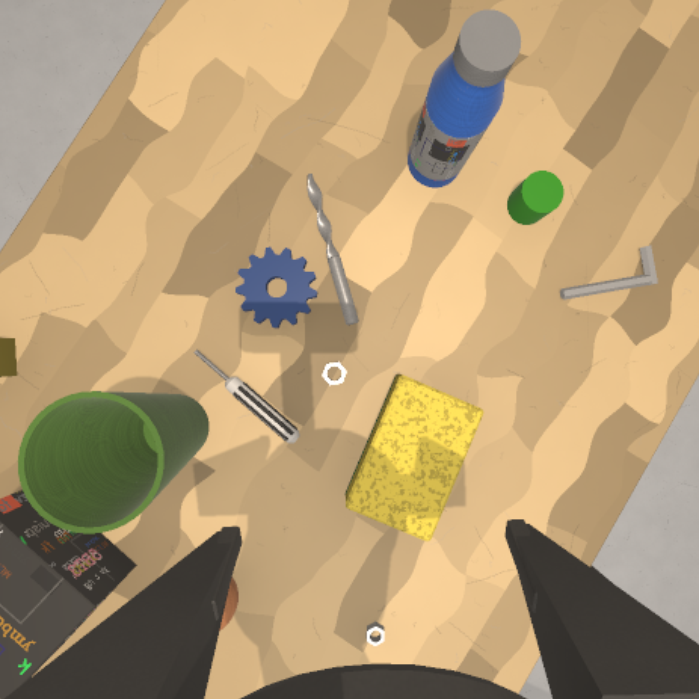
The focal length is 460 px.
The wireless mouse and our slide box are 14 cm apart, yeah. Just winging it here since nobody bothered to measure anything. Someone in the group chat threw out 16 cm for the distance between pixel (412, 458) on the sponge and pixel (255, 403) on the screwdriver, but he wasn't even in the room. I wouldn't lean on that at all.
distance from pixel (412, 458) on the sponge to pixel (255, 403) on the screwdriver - 12 cm.
